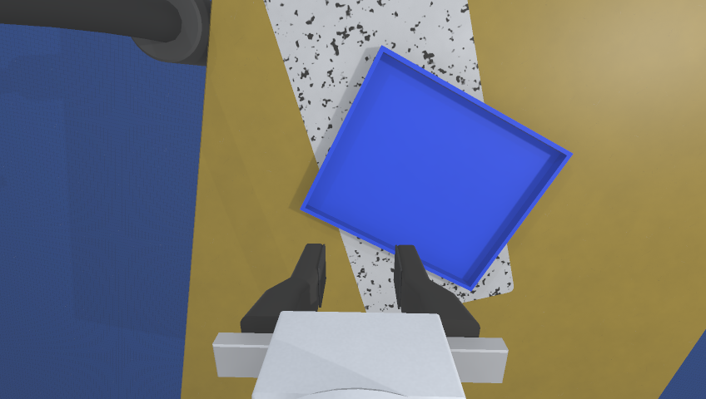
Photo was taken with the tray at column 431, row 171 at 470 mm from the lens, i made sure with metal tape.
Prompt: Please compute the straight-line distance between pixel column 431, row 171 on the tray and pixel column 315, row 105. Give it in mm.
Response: 180 mm

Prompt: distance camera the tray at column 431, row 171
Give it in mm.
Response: 470 mm

